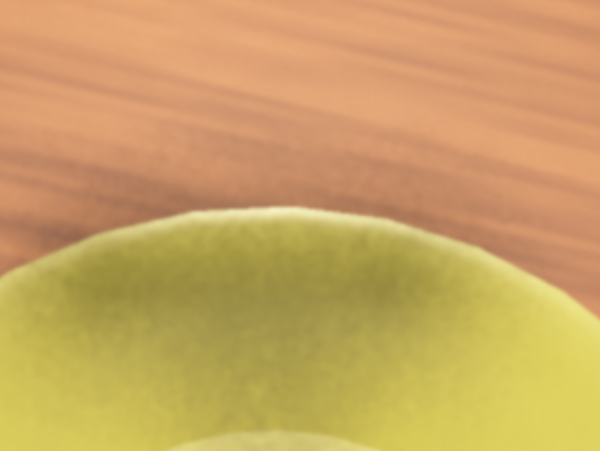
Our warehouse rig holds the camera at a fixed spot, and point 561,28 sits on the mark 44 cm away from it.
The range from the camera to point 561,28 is 44 cm.
